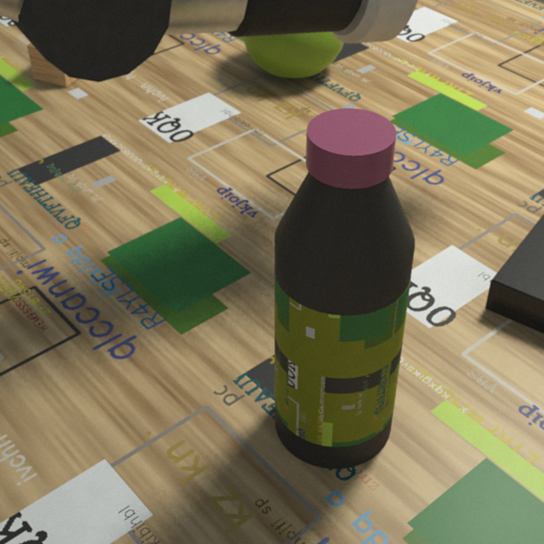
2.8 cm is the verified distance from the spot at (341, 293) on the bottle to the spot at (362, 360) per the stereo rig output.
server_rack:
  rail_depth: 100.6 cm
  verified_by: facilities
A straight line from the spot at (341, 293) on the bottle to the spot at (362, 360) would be 2.8 cm long.
